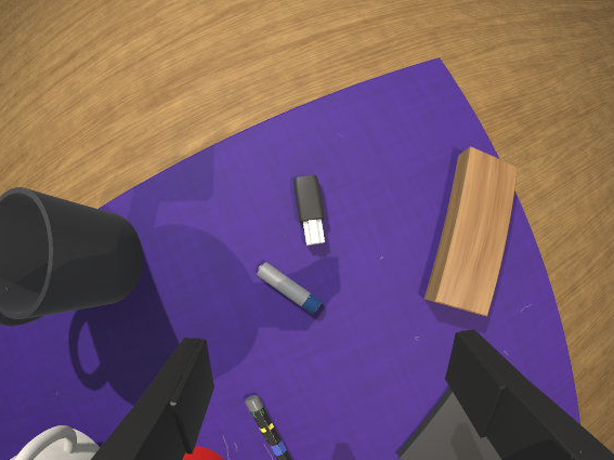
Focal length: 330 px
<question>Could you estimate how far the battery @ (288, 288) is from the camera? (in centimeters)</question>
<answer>20.1</answer>
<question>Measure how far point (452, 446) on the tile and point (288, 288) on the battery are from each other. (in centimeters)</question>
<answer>17.3</answer>
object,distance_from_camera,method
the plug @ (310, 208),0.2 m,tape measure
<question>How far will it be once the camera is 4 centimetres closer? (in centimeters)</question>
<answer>16</answer>
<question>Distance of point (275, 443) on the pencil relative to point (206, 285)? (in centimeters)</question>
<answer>11.7</answer>
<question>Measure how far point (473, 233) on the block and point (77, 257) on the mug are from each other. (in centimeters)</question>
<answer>22.6</answer>
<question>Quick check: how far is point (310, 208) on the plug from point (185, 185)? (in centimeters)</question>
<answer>8.8</answer>
